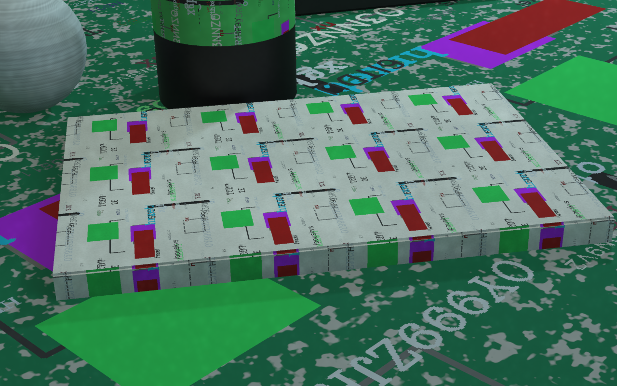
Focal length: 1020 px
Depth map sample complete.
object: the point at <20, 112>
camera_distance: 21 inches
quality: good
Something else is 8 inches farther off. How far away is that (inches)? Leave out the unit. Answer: 29
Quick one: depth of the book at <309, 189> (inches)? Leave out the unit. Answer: 17.2
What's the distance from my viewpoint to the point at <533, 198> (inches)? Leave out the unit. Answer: 16.8
